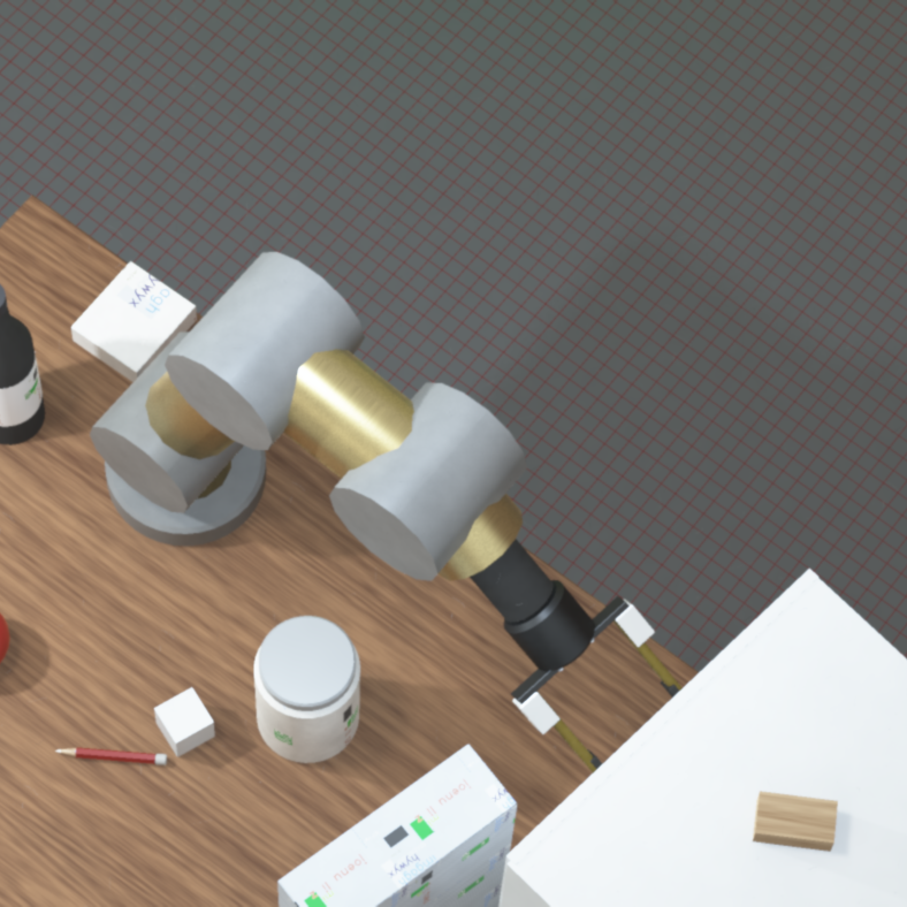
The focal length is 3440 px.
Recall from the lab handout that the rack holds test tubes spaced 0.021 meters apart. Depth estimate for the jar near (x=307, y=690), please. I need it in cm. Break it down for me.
Actual size ≈ 8.5 cm
Endpoints: (256, 689), (359, 689)
Apparent size = 359 - 256 = 103 px
Depth = focal length · actual size / apparent size = 3440 · 8.5 / 103 = 283.9 cm
